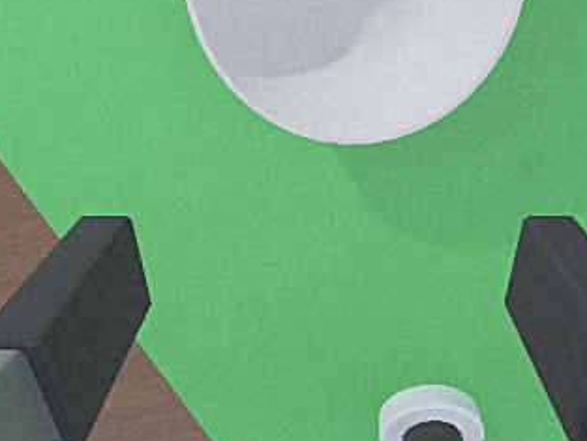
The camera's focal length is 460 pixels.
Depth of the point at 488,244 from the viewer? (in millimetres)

318 mm

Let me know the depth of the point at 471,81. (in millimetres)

215 mm

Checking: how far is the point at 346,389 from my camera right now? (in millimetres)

414 mm

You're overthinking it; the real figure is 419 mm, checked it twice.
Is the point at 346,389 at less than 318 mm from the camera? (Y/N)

N

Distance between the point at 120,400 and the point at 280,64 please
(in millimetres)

1991 mm

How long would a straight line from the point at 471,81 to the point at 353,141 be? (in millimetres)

67 mm

